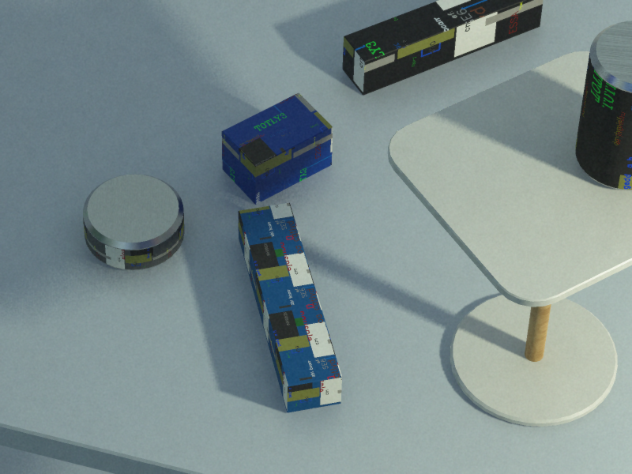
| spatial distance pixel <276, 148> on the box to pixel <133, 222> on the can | 0.14 m |
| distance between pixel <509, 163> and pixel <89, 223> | 0.4 m |
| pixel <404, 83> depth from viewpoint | 2.13 m |
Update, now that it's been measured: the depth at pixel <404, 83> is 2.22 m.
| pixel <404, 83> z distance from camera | 2.22 m |
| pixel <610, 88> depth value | 1.73 m |
